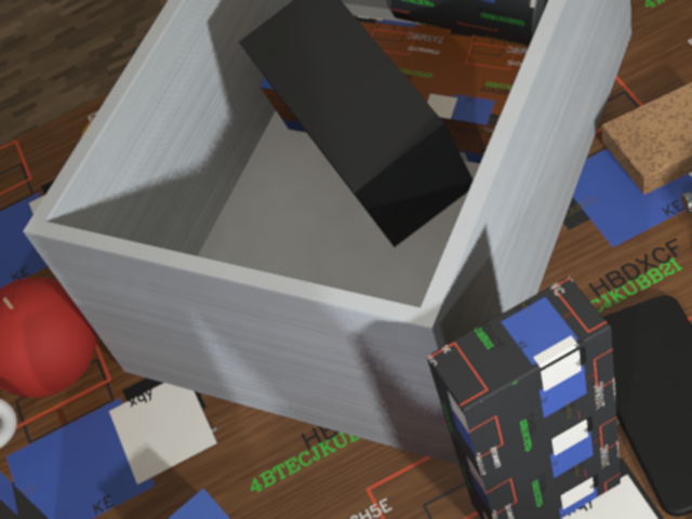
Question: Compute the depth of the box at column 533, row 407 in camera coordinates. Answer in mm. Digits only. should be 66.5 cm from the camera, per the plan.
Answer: 602

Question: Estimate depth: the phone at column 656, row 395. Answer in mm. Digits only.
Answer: 746

